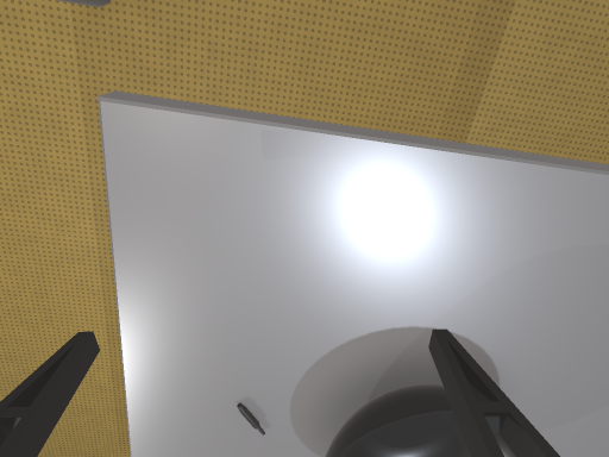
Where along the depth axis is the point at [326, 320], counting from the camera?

29.8 centimetres

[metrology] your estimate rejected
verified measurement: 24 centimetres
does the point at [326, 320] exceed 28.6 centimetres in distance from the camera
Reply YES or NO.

NO

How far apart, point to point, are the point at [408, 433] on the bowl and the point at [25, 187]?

89.7 centimetres

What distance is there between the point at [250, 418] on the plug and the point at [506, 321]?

19.3 centimetres

